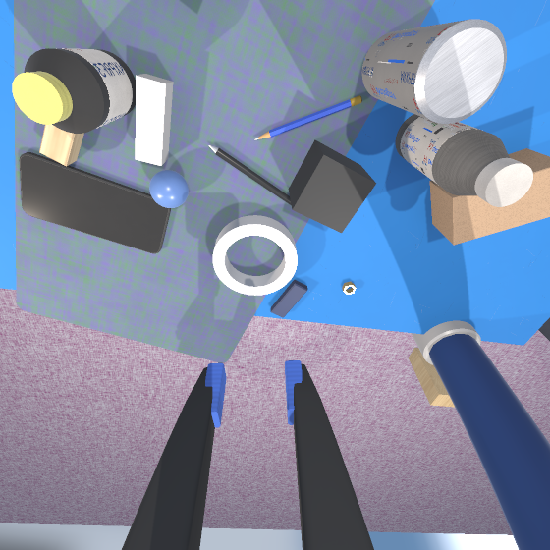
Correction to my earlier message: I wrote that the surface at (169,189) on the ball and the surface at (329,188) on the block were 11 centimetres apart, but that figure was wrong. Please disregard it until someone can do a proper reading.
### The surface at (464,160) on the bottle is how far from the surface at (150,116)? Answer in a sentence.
The straight-line distance between the surface at (464,160) on the bottle and the surface at (150,116) is 26.8 centimetres.

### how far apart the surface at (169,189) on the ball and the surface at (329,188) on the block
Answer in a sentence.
The distance from the surface at (169,189) on the ball to the surface at (329,188) on the block is 16.1 centimetres.

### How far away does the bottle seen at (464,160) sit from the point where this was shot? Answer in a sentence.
The depth at the bottle seen at (464,160) is 22.9 centimetres.

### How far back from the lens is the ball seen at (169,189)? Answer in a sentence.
The ball seen at (169,189) is at a depth of 31.6 centimetres.

